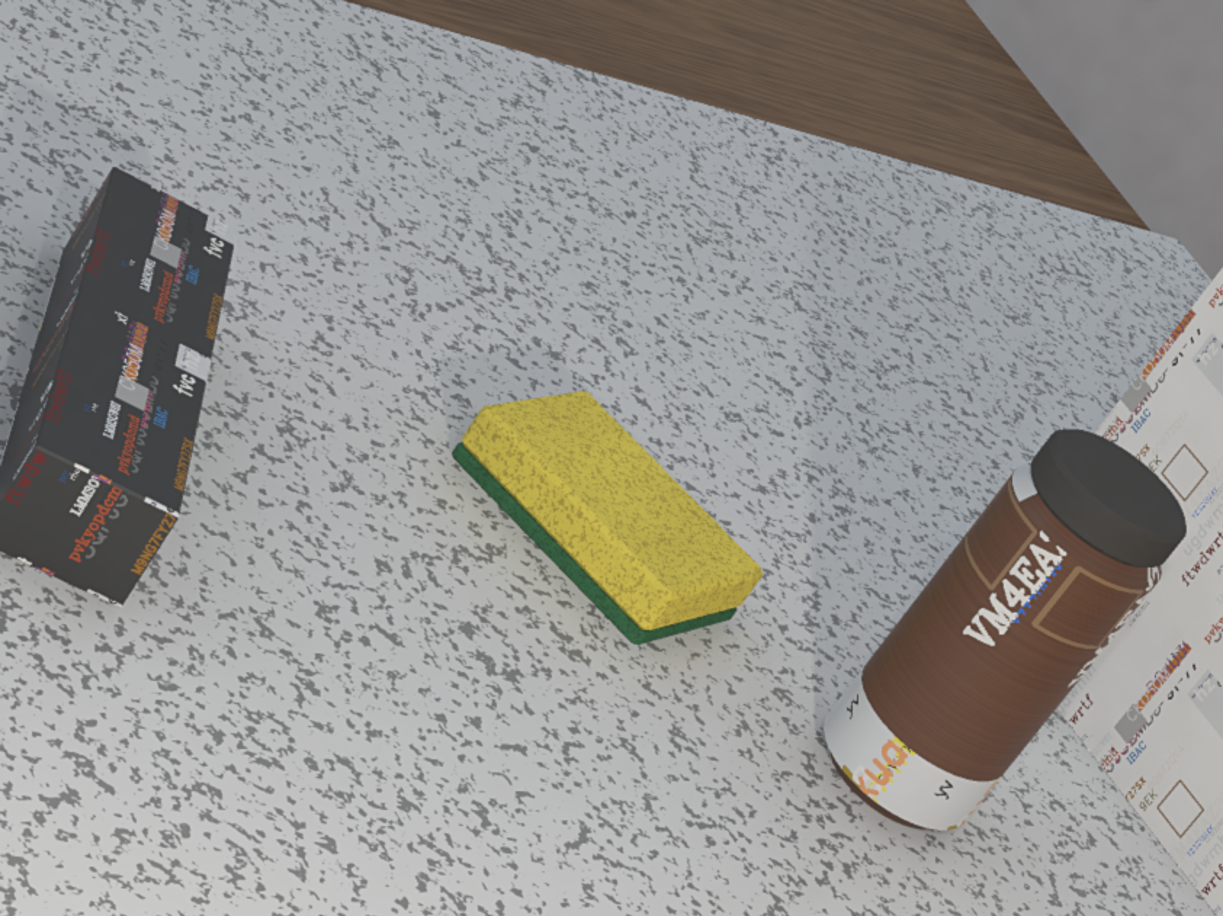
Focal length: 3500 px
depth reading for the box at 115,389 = 1052 mm
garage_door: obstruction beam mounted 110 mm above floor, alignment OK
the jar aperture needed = 60 mm
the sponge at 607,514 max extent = 107 mm
